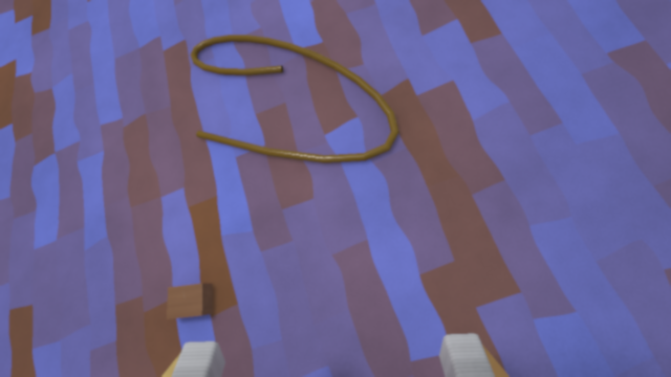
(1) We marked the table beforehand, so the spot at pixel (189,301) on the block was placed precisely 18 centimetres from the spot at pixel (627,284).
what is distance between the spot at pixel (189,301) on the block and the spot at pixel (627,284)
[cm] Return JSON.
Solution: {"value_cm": 18}
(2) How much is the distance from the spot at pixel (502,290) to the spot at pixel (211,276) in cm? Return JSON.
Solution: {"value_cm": 13.1}
